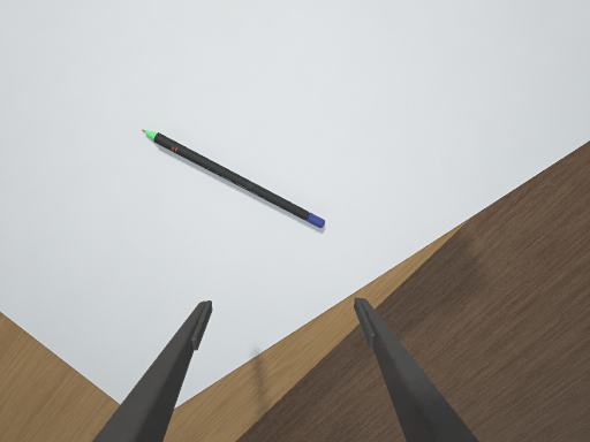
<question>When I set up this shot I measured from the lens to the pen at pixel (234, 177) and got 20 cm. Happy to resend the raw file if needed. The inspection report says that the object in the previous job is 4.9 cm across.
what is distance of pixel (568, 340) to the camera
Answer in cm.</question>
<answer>115.5</answer>
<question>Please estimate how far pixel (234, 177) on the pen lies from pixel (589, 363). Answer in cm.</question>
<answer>173.9</answer>
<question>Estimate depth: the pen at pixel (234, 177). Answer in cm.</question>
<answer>20</answer>
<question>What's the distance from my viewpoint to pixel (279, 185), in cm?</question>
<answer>21</answer>
